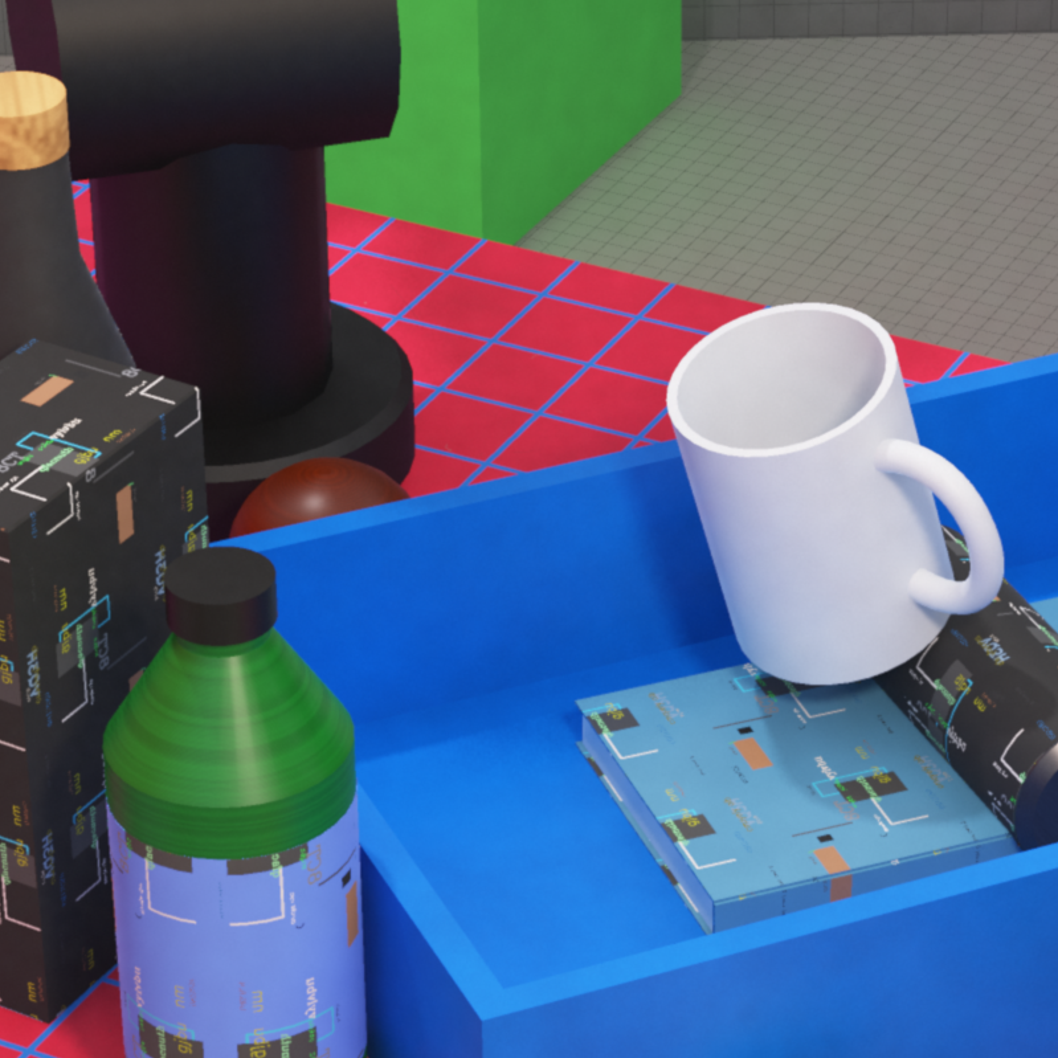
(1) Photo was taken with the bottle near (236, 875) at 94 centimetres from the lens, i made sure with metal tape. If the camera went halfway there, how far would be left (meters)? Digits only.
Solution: 0.47
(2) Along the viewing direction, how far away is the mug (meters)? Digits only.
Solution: 1.04
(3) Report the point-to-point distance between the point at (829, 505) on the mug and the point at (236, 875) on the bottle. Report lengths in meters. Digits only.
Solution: 0.17
